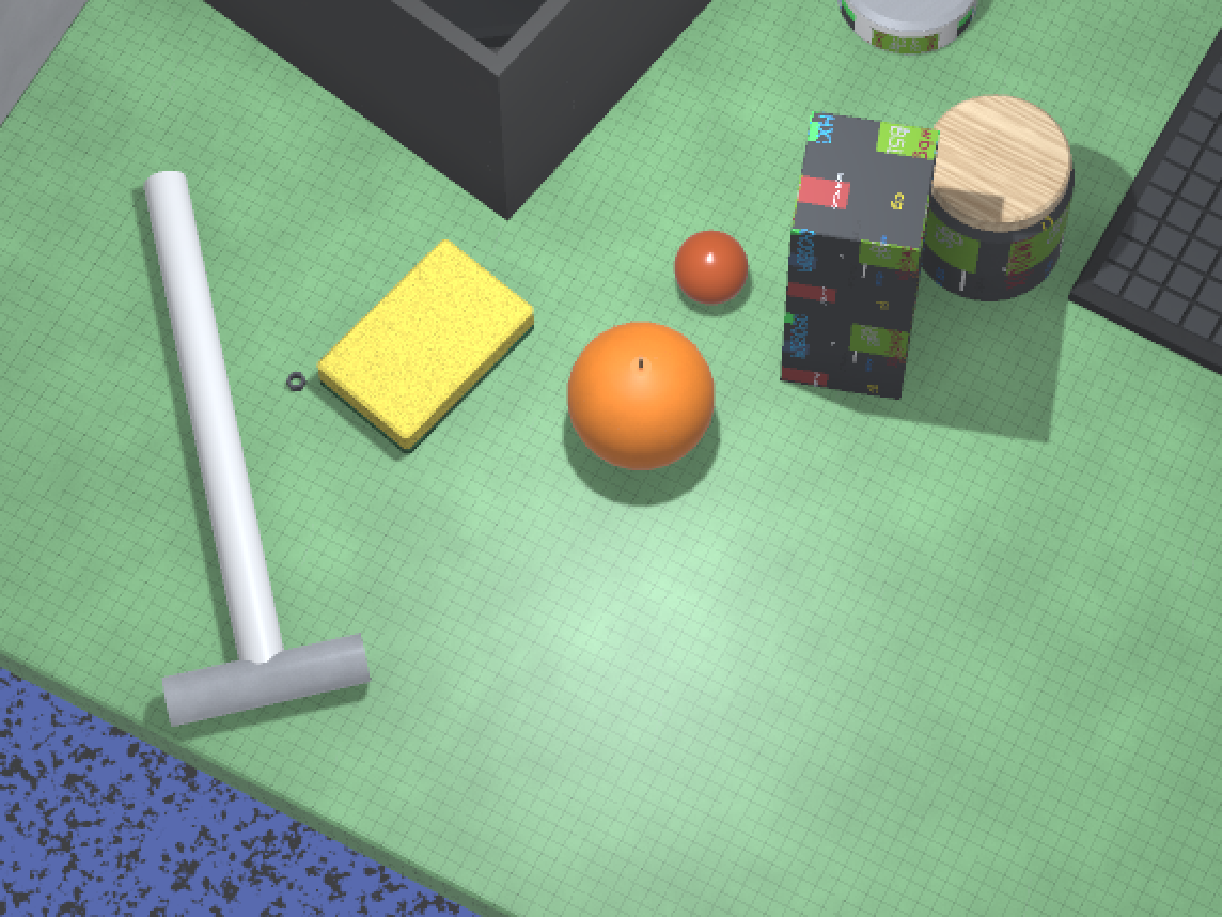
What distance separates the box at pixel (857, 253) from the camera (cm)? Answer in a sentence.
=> The camera is separated from the box at pixel (857, 253) by 206 centimeters.
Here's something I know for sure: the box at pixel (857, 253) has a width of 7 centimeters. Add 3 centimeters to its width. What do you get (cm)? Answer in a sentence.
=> Going by the figure you gave, it's 10 centimeters.
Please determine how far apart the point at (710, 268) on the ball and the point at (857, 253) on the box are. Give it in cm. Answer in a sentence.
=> Taking depth into account, the point at (710, 268) on the ball and the point at (857, 253) on the box are 16 centimeters apart.
